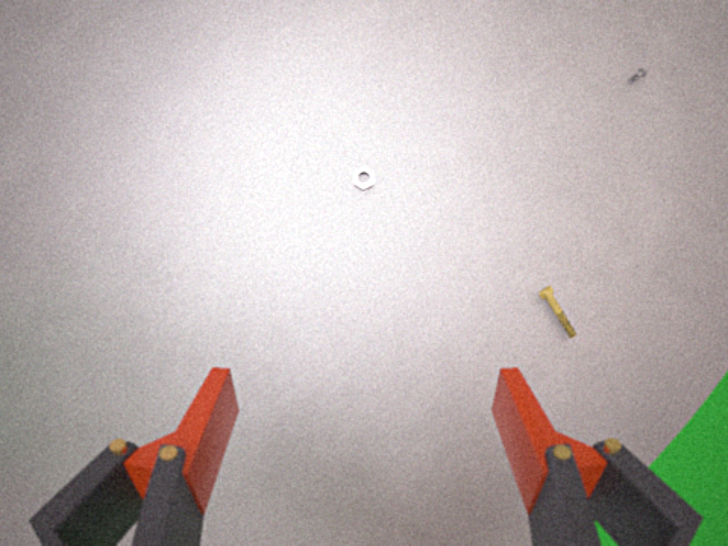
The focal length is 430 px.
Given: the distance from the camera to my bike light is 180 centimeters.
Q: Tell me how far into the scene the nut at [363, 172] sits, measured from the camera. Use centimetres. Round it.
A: about 27 centimeters
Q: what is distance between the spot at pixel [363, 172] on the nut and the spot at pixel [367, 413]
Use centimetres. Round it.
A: about 15 centimeters
